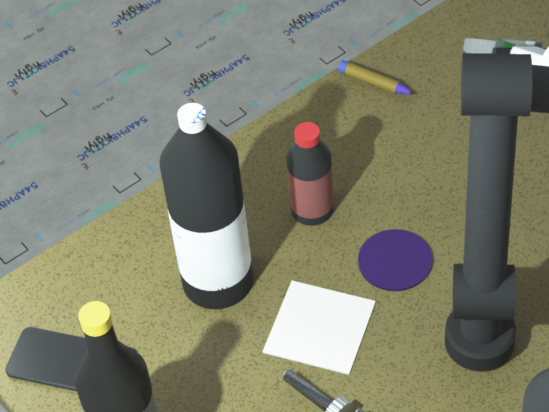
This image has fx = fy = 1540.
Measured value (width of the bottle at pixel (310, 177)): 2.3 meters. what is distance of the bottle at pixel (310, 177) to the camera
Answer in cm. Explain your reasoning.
2.3 meters can't be right, so I'll go by the picture.
Physical size: about 5.4 cm
Edges: (287, 175), (331, 172)
Size in the image = sqrt((331 - 287)^2 + (175 - 172)^2) = 44 px
Depth = focal length * physical size / size in the image = 1540 * 5.4 / 44 = 189.0 cm
